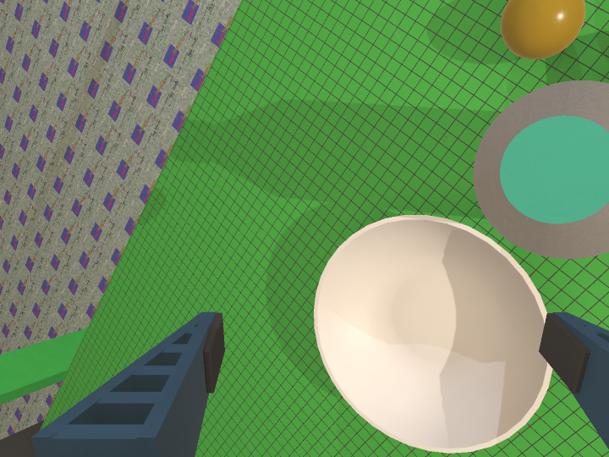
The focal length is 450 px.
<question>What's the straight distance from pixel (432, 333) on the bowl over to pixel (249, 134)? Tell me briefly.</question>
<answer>Looks like 22.5 cm.</answer>
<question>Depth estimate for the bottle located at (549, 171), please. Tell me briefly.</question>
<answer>About 12.8 cm.</answer>
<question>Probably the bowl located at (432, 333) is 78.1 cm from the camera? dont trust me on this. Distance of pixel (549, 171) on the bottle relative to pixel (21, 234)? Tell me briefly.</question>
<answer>My estimate is 257.1 cm.</answer>
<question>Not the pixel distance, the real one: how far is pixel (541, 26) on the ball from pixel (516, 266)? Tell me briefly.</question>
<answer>About 13 cm.</answer>
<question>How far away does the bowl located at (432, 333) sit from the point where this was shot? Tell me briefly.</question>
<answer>It's roughly 32.8 cm from the lens.</answer>
